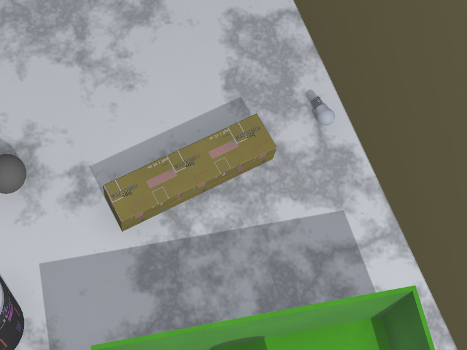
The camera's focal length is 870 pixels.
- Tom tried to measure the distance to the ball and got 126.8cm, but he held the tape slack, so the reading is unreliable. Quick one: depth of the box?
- 92.3cm
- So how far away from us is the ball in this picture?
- 91.2cm
